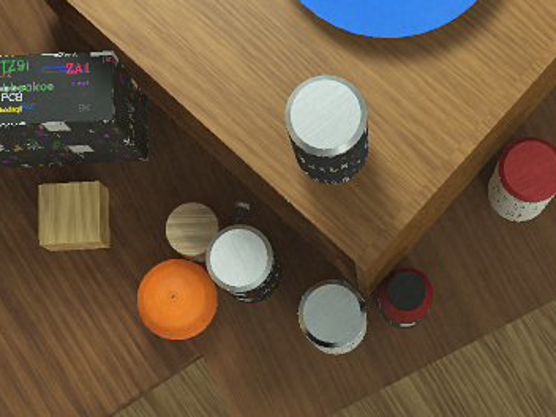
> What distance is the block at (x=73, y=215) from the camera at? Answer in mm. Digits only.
1353
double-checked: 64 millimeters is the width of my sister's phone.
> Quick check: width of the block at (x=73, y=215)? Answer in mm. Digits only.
57
